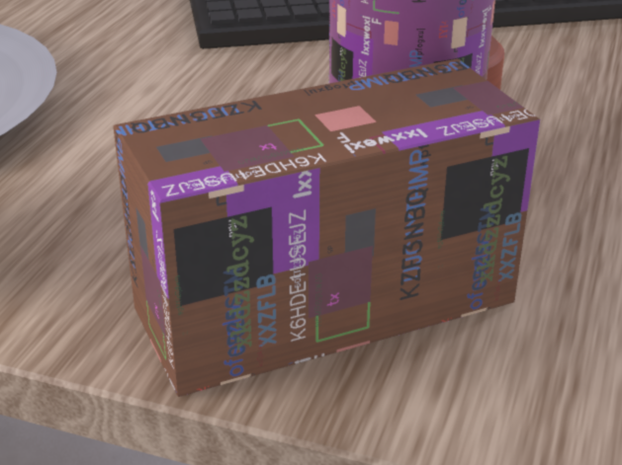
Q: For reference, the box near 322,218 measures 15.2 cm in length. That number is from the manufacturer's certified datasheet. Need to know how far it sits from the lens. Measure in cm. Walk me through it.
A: Physical size ≈ 15.2 cm (your figure)
Edge pixels: (130, 263), (530, 186)
Apparent size = √((530 - 130)² + (263 - 186)²) = 407 px
Focal length ≈ 1040 px
Distance = focal length · physical size / apparent size = 1040 · 15.2 / 407 = 38.8 cm
